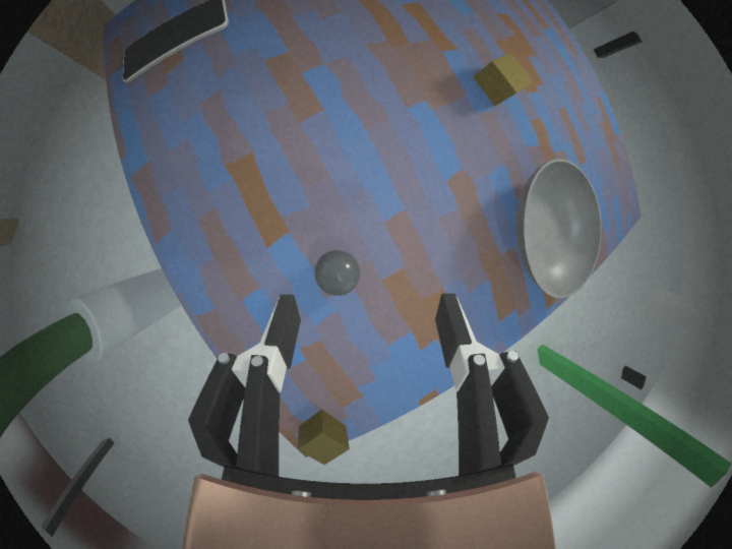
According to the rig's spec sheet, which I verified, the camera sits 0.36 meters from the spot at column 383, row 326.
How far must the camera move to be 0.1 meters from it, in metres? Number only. 0.26
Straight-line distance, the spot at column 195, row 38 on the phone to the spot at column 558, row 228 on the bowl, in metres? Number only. 0.701
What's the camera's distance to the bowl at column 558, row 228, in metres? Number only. 0.378
